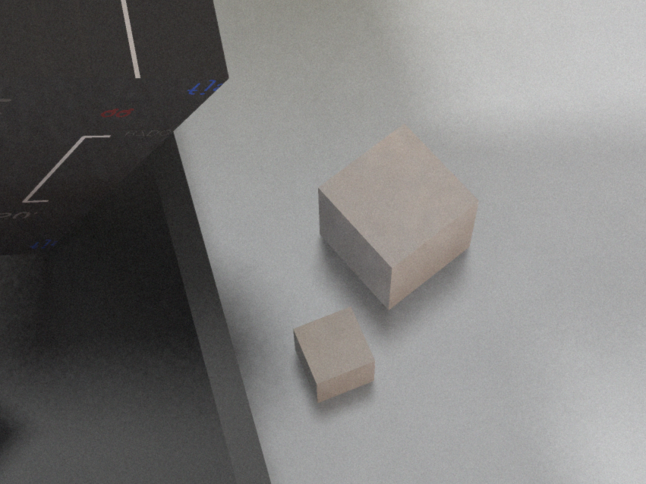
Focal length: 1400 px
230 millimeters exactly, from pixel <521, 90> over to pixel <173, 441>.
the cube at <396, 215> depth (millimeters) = 577
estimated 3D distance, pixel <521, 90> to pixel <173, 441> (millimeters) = 230
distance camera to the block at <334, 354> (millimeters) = 576
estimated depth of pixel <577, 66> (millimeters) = 660
